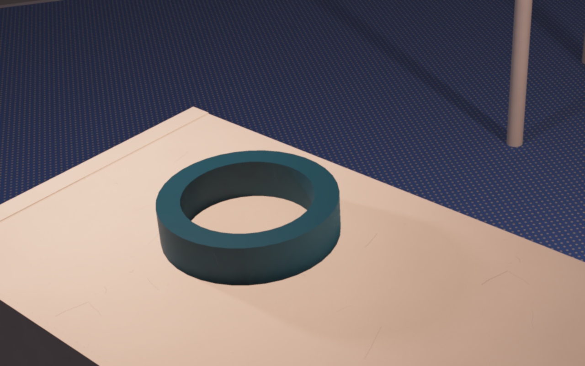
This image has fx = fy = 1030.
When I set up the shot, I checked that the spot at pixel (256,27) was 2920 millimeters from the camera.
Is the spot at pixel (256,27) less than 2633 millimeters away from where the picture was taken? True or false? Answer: False.
